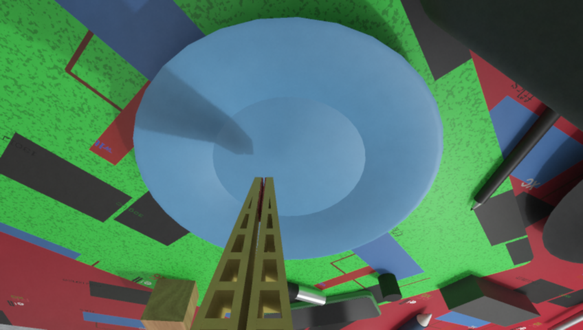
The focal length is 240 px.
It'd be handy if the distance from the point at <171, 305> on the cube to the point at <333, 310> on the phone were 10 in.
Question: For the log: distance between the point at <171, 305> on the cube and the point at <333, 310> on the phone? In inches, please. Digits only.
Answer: 7.1

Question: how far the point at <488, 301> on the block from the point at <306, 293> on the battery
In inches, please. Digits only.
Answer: 7.2

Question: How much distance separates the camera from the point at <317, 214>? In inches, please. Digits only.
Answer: 7.1

